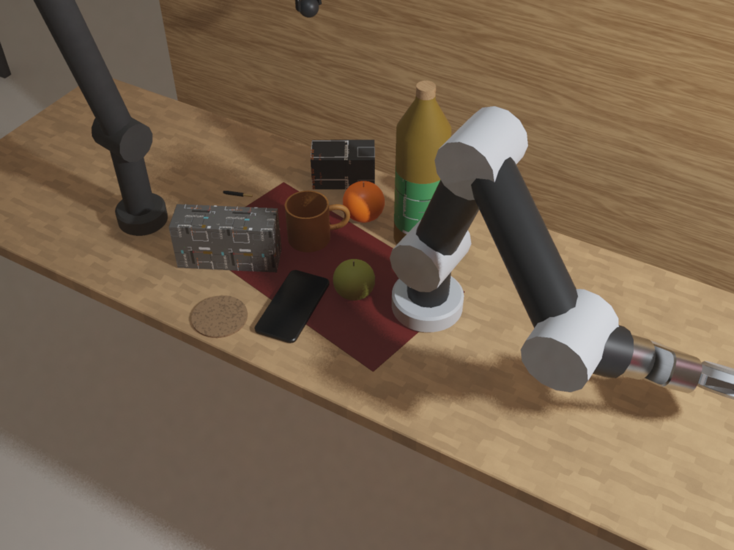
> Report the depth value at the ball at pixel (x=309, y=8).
1.63 m
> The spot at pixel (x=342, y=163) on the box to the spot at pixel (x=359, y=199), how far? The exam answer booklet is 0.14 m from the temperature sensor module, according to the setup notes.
0.11 m
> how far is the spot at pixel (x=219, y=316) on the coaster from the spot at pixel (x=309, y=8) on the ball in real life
0.64 m
